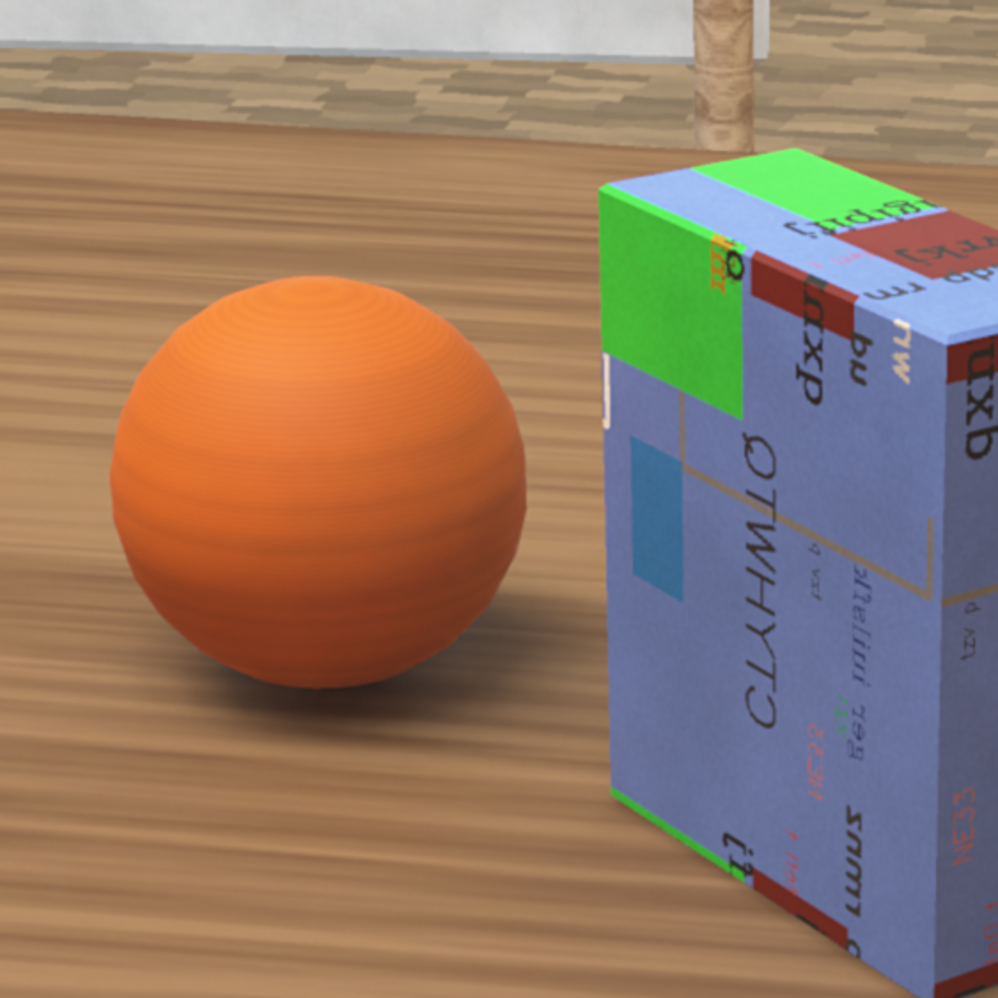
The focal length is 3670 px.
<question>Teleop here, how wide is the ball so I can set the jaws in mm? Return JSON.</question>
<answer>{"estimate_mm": 55}</answer>
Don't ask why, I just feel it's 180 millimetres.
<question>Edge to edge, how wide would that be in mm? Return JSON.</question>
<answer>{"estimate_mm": 55}</answer>
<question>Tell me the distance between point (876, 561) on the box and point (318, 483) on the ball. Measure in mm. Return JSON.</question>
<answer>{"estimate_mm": 96}</answer>
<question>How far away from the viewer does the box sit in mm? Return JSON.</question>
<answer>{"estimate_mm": 422}</answer>
